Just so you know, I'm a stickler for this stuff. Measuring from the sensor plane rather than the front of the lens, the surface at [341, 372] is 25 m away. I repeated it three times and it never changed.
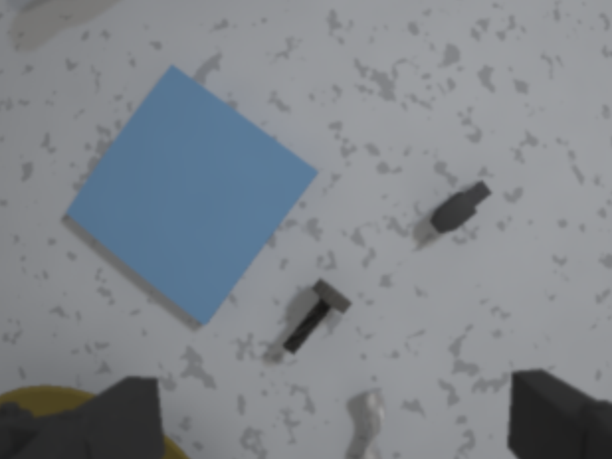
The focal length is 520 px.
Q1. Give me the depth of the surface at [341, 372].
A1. That 25 m doesn't fit this picture. I'd estimate 24.7 cm.

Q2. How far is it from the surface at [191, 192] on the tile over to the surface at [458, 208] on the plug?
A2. 12.5 cm

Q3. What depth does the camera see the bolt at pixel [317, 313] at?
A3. 23.5 cm

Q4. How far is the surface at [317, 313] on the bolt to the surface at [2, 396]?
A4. 16.8 cm

